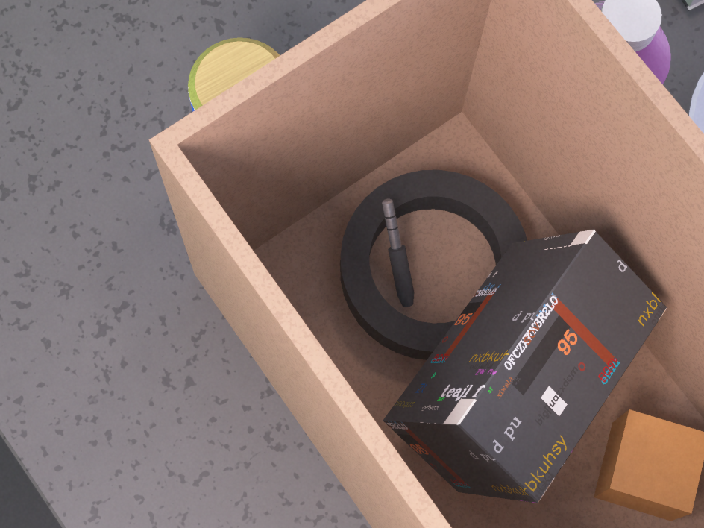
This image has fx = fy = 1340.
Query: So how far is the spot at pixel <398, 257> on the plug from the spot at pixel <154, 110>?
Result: 183 millimetres
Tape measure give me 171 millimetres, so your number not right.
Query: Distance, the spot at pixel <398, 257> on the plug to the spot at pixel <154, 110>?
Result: 171 millimetres
